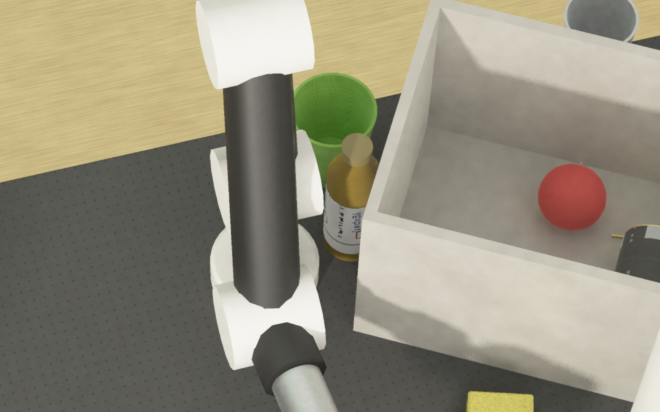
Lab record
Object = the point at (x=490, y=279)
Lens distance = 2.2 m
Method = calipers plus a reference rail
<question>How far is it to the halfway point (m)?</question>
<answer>1.1 m.</answer>
